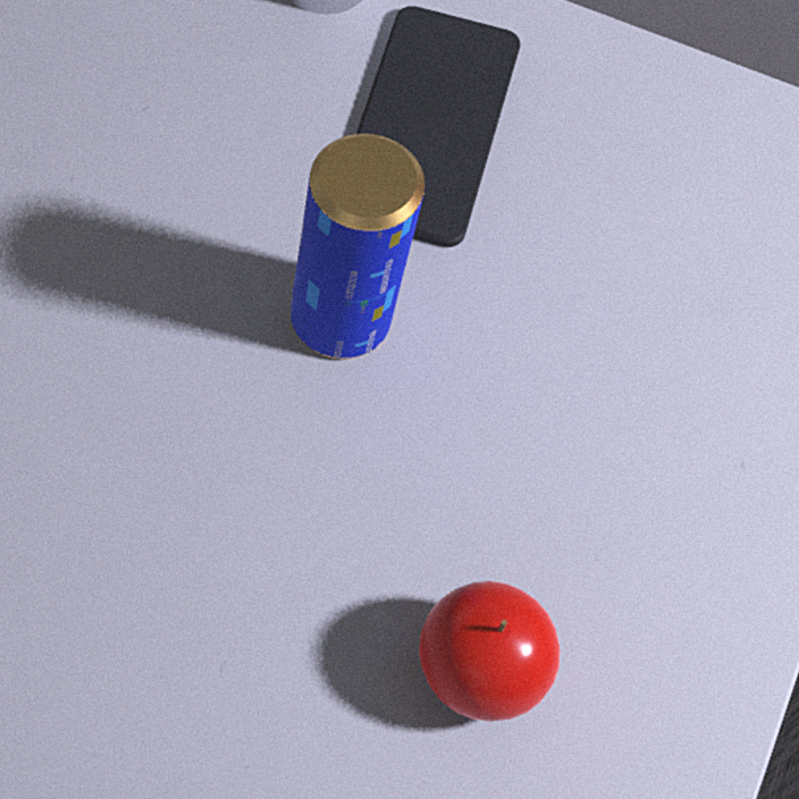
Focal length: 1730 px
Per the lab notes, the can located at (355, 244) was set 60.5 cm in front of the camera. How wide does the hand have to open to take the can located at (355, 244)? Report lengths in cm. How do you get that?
Distance from the camera = 60.5 cm (from the question)
Endpoints: (302, 233), (406, 259)
Apparent size = sqrt((406 - 302)^2 + (259 - 233)^2) = 107 px
True size = distance from the camera * apparent size / focal length = 60.5 * 107 / 1730 = 3.7 cm
